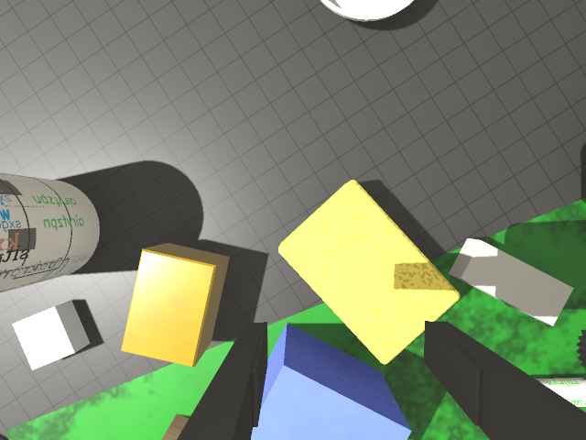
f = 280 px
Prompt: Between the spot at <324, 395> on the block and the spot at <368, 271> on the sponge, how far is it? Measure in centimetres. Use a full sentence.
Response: A straight line from the spot at <368, 271> on the sponge to the spot at <324, 395> on the block would be 7.8 centimetres long.

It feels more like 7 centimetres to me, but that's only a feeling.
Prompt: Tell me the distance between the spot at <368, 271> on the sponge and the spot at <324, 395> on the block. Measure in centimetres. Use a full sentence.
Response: The Euclidean distance from the spot at <368, 271> on the sponge to the spot at <324, 395> on the block measures 7.8 centimetres.

